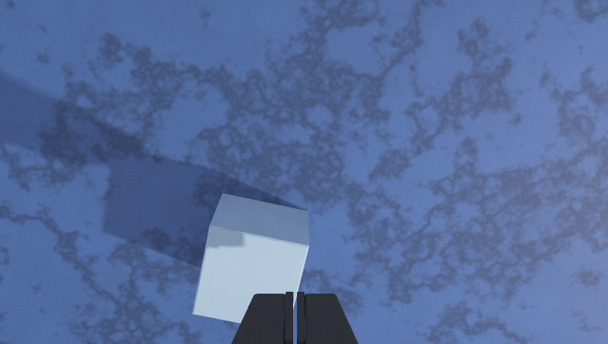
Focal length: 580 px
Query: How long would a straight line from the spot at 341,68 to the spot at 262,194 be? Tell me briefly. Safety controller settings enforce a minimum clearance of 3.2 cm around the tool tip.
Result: Just about 4.5 cm.
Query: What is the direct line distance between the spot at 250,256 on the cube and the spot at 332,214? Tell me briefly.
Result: Around 3.5 cm, point to point.
